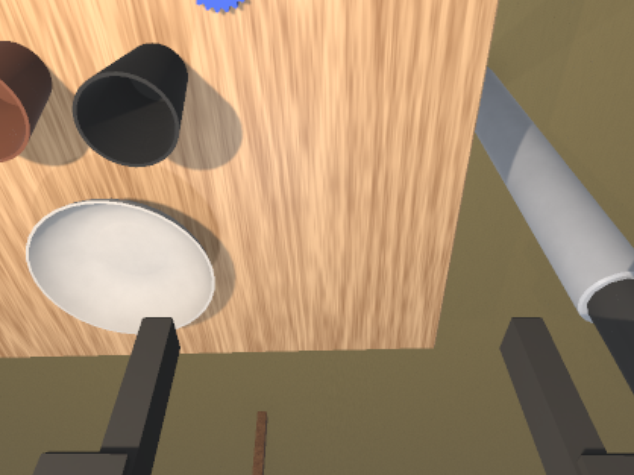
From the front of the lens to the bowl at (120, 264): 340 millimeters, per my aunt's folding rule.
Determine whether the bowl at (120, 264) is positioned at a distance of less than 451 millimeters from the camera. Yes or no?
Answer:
Yes
